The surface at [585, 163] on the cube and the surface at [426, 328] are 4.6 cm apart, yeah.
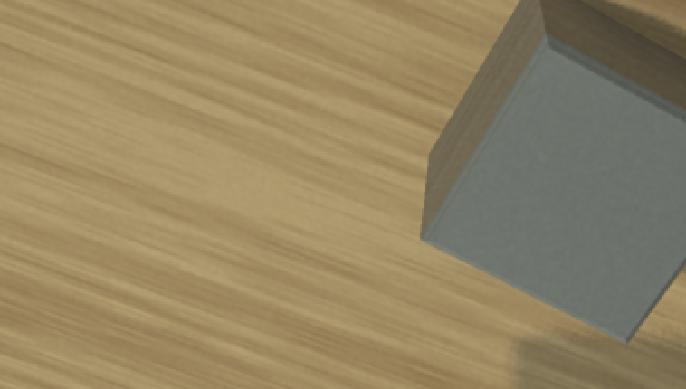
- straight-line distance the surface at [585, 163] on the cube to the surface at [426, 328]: 4.6 cm
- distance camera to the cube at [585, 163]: 10.9 cm
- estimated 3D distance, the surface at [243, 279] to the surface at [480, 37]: 4.5 cm
